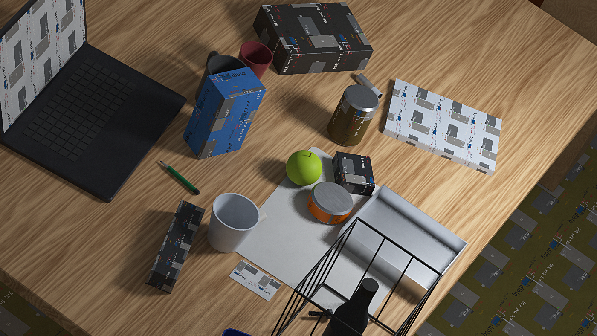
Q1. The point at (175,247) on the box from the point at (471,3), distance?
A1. 3.9 feet.

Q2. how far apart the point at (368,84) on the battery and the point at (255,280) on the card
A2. 2.1 feet.

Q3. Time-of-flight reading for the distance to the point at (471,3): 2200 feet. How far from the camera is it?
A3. I think there's been a mix-up: it looks like 12.9 feet, not 2200 feet.

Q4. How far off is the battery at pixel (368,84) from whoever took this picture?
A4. 11.8 feet.

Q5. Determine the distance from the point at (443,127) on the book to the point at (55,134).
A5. 2.8 feet.

